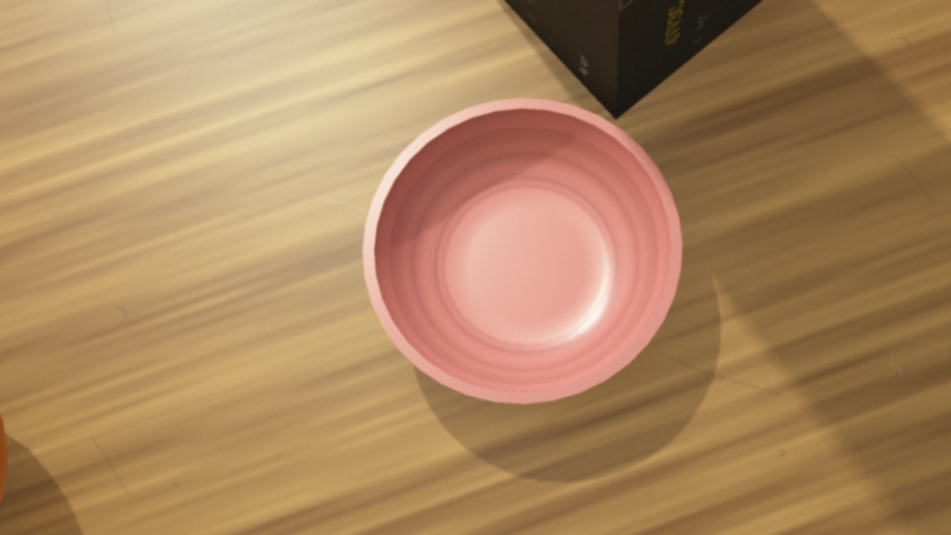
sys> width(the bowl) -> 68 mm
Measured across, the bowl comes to 68 mm.
